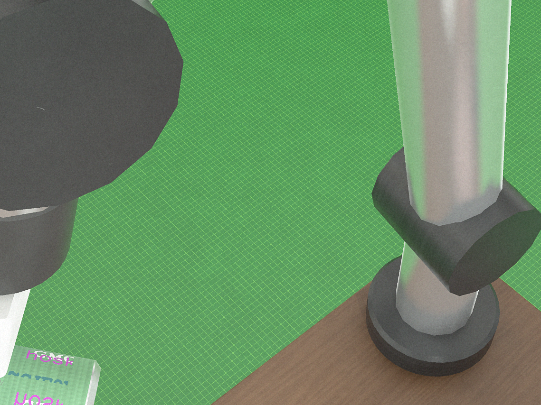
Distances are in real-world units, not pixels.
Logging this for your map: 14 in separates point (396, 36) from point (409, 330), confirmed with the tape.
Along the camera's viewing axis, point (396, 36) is 20.6 in out.
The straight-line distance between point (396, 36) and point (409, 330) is 14 in.
